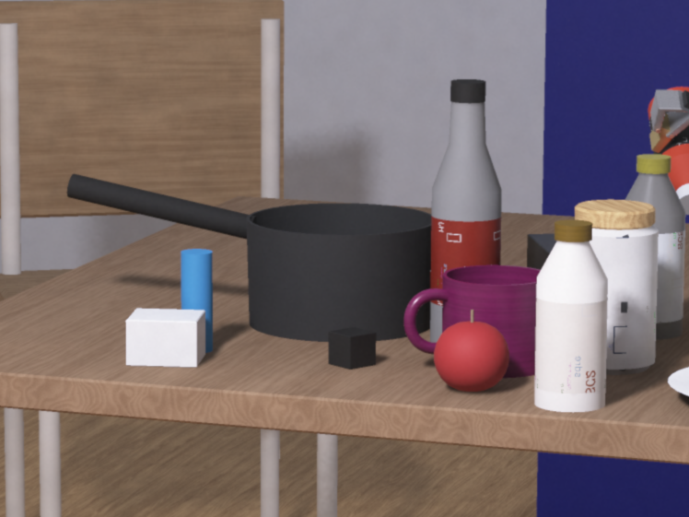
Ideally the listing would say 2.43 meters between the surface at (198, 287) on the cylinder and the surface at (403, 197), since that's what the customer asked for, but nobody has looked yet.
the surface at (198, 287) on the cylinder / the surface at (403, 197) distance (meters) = 2.9
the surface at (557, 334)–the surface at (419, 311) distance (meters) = 0.31
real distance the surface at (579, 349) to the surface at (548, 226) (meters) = 0.86
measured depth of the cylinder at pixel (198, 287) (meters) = 2.64
